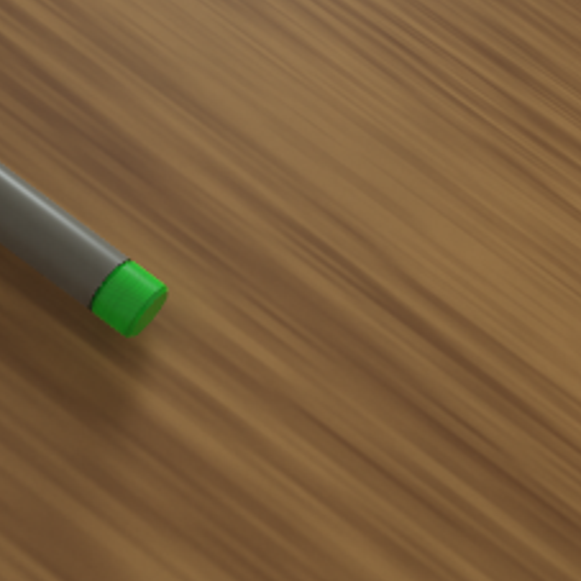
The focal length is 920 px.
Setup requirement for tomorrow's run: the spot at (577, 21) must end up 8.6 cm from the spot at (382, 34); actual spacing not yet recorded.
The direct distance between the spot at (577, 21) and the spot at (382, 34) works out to 9.3 cm.
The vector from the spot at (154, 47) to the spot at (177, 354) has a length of 9.8 cm.
